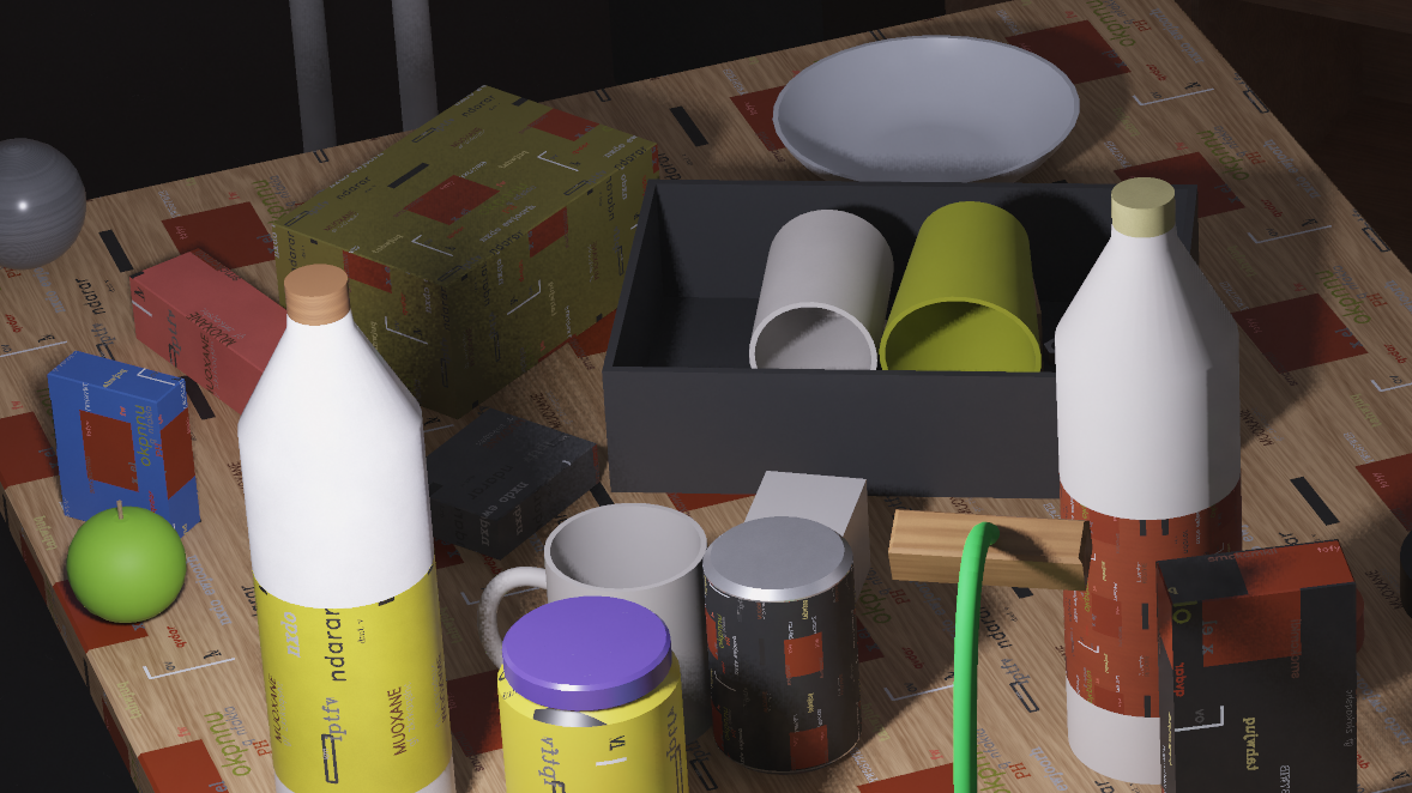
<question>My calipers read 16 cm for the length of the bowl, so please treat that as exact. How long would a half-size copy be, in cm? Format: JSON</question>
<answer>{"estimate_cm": 8}</answer>
